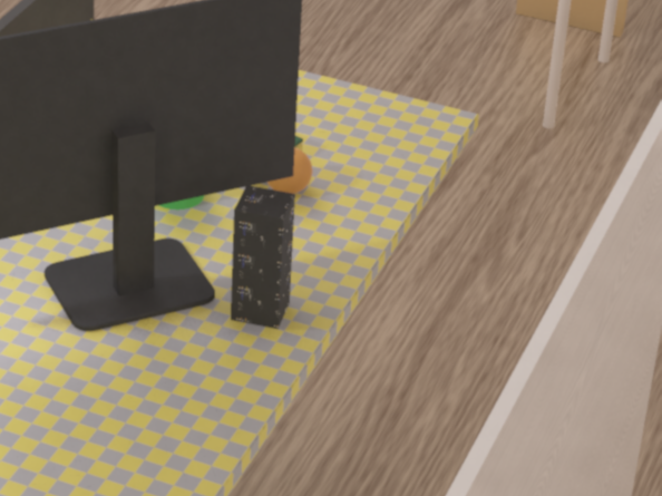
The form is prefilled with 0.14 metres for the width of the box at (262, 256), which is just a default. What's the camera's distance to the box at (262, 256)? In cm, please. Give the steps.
Real size ≈ 8.3 cm
Endpoints: (233, 255), (290, 258)
Apparent size = √((290 - 233)² + (258 - 255)²) = 57 px
Focal length ≈ 2050 px
Depth = focal length · real size / apparent size = 2050 · 8.3 / 57 = 298.5 cm
